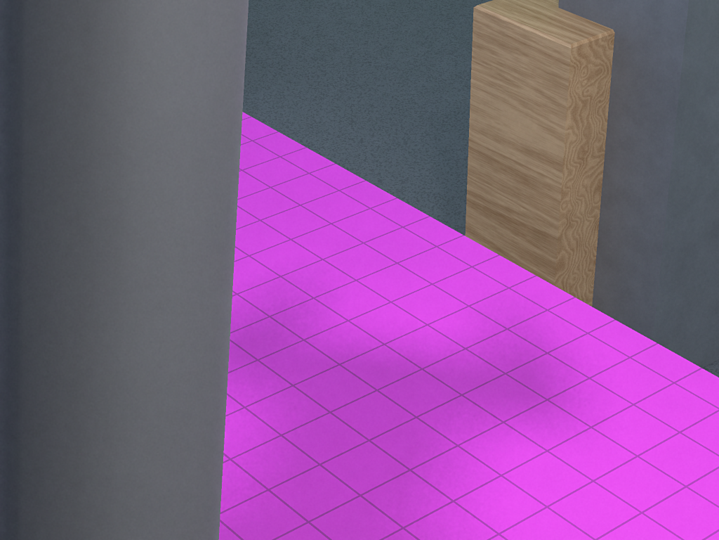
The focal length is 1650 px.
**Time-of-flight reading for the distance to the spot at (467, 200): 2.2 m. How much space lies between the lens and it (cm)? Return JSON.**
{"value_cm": 220}

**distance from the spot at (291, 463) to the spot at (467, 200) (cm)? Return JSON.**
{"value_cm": 146.4}

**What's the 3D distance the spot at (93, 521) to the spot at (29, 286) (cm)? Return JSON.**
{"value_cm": 5.2}

